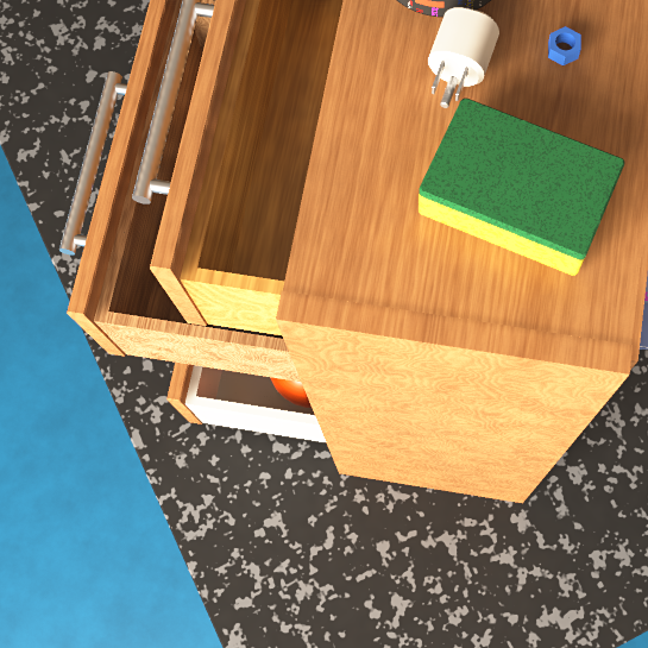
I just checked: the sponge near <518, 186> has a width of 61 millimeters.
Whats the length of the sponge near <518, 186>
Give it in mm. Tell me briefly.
It's 87 millimeters long.
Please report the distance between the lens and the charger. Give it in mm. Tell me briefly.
The camera is 498 millimeters from the charger.
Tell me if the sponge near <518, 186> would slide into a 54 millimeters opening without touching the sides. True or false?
False.
